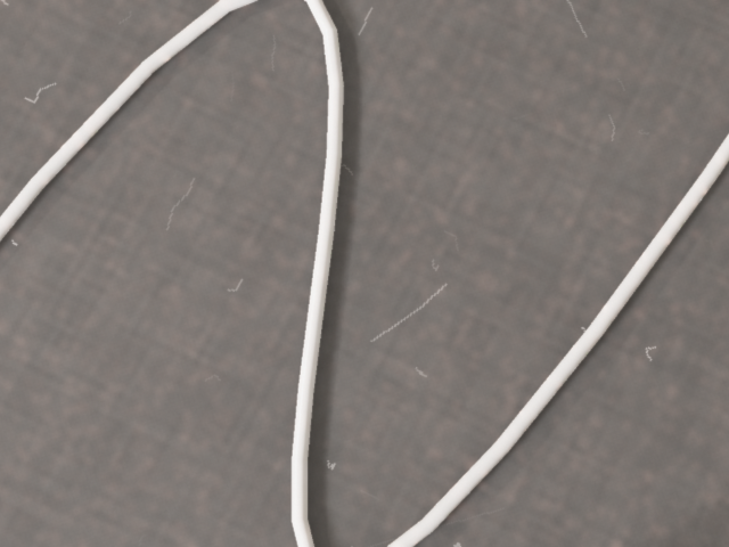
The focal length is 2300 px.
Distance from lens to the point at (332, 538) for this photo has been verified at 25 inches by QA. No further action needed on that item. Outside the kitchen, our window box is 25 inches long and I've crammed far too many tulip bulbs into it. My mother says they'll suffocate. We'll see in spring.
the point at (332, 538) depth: 25 inches.
